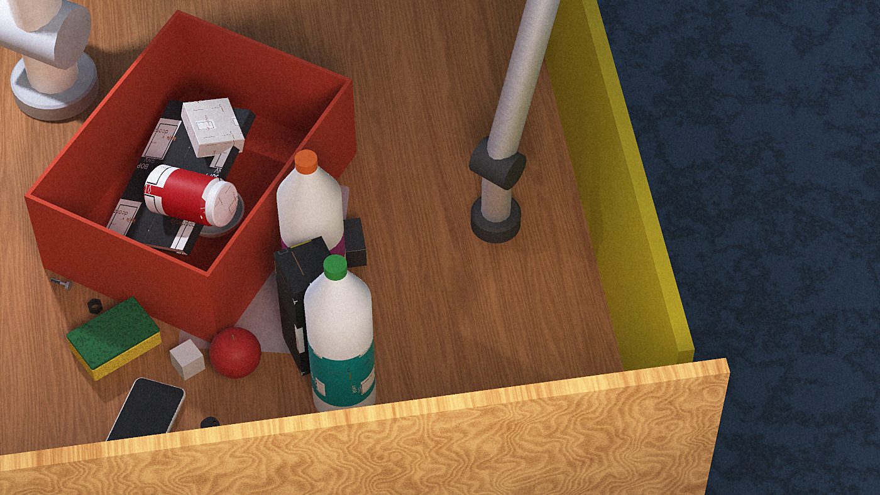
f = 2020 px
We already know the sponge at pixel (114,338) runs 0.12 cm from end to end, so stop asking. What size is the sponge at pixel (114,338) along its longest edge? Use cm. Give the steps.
0.12 cm can't be right, so I'll go by the picture.
Depth ≈ 283.0 cm
Opposite edges: (78, 359), (149, 317)
Span in pixels = √((149 − 78)² + (359 − 317)²) = 82 px
Real span = depth × span in pixels ÷ focal length = 283.0 × 82 ÷ 2020 = 11.5 cm
